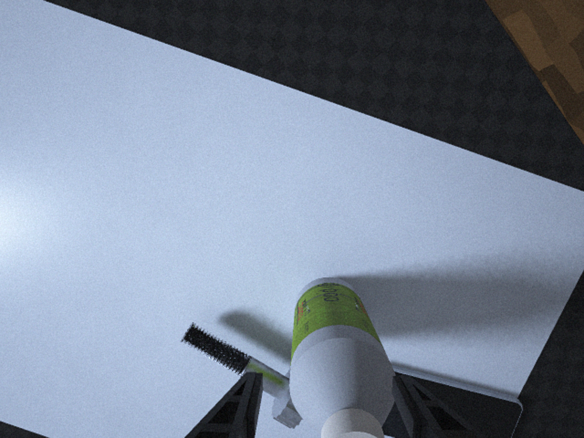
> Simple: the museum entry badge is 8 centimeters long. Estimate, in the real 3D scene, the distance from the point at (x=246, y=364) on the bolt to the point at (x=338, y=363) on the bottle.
12.9 centimeters
